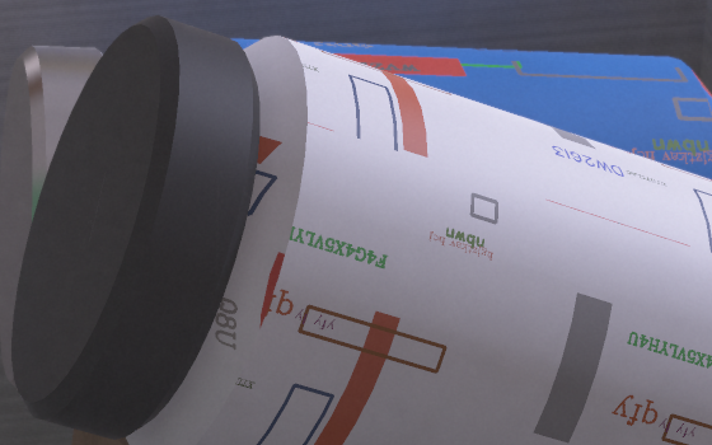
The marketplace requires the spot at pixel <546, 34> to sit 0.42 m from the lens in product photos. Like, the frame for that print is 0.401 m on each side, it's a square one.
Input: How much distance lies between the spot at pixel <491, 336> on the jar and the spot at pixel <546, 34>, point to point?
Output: 0.178 m
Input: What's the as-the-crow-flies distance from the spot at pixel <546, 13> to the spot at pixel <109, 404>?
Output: 0.194 m
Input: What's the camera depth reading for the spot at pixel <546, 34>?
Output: 0.544 m
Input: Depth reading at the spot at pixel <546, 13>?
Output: 0.541 m
